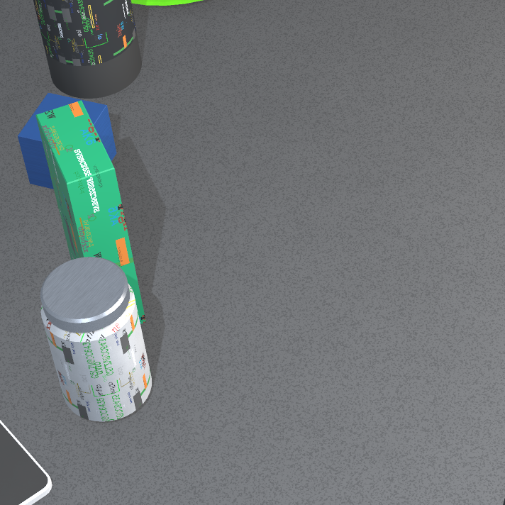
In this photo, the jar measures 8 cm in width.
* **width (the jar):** 8 cm
